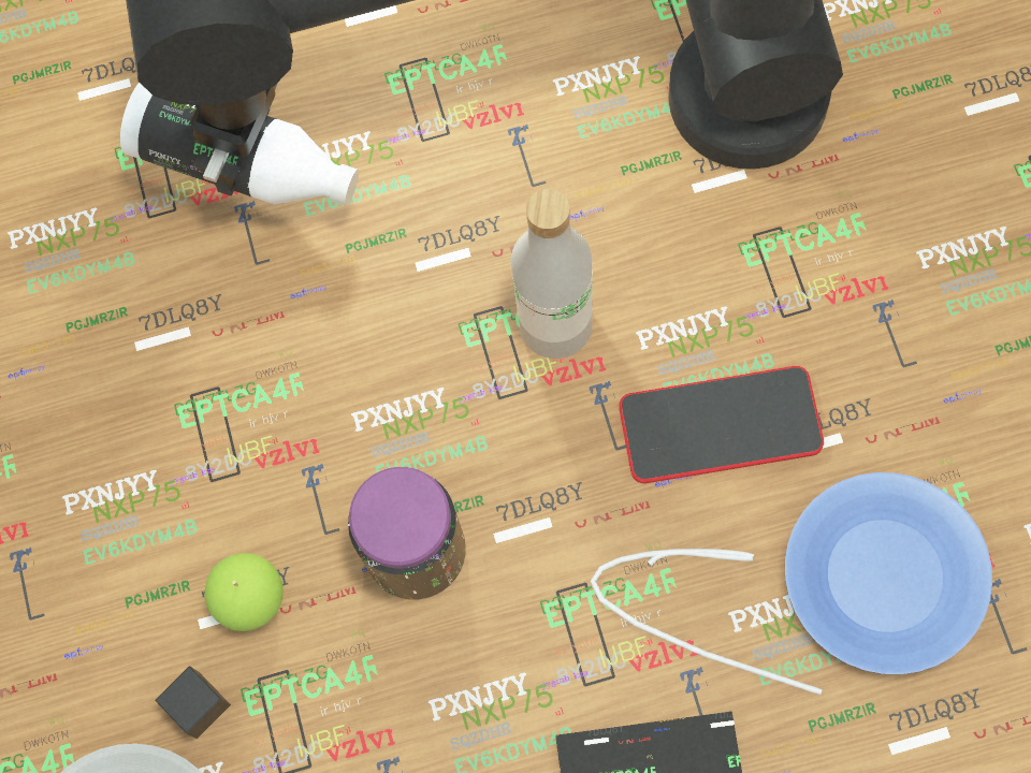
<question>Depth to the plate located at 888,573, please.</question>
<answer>around 132 centimeters</answer>
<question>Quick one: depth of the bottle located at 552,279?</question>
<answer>around 124 centimeters</answer>
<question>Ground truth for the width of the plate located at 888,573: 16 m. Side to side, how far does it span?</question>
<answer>That 16 m doesn't fit this picture. I'd estimate 16 centimeters.</answer>
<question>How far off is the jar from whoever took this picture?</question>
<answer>around 123 centimeters</answer>
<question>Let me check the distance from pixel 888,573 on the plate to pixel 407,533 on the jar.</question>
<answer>around 38 centimeters</answer>
